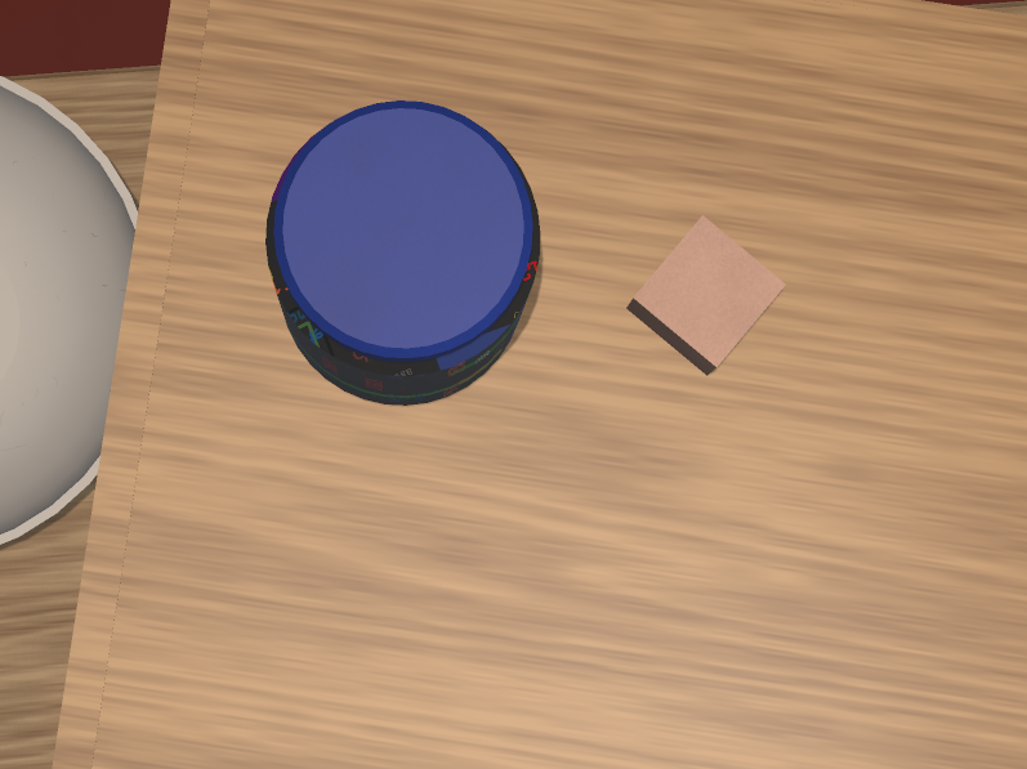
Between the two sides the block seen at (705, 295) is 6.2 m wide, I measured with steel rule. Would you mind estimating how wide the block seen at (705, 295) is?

I think there's been a mix-up: it looks like 0.026 m, not 6.2 m.

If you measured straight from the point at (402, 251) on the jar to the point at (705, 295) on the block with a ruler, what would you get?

about 0.12 m

